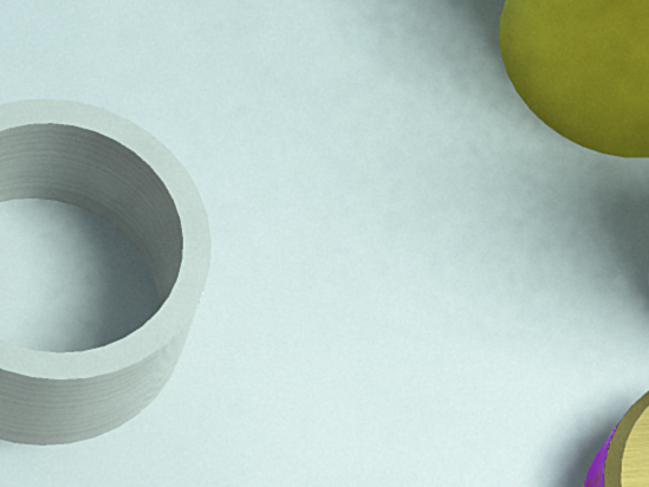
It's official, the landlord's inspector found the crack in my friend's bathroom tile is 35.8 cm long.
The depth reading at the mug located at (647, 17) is 86.7 cm.
